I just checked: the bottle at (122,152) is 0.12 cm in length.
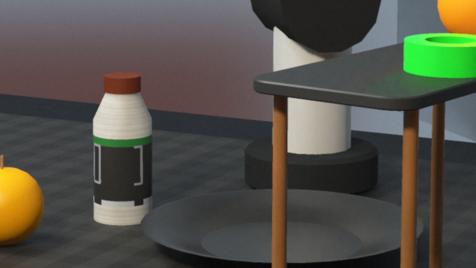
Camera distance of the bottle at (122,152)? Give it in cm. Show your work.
0.12 cm can't be right, so I'll go by the picture.
Actual span ≈ 12.3 cm
Opposite edges: (121, 72), (123, 224)
Apparent span = √((123 − 121)² + (224 − 72)²) = 152 px
Focal length ≈ 1580 px
Depth = focal length × actual span ÷ apparent span = 1580 × 12.3 ÷ 152 = 127.9 cm
